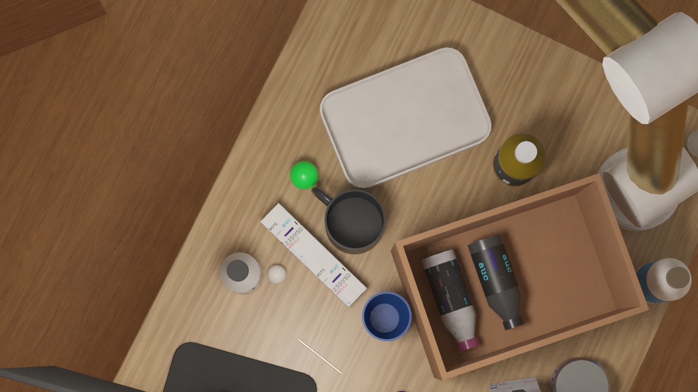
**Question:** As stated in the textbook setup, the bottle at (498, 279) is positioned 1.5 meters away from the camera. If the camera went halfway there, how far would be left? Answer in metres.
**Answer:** 0.75 meters

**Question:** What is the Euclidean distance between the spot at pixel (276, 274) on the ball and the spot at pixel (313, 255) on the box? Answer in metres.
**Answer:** ~0.05 meters

